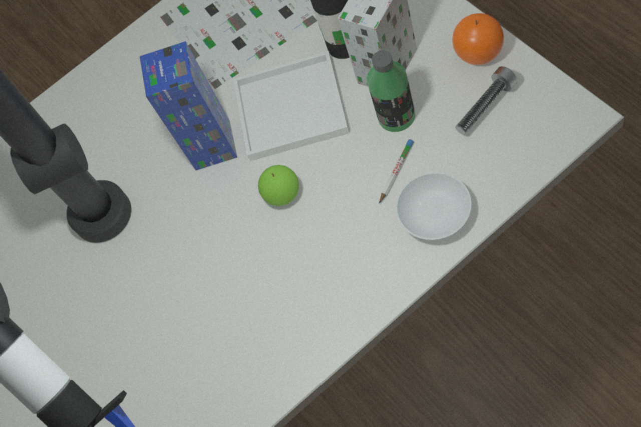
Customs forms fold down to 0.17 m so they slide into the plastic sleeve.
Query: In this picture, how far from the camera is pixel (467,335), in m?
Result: Pixel (467,335) sits about 2 m away.
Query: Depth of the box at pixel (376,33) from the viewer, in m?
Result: Roughly 1.3 m.
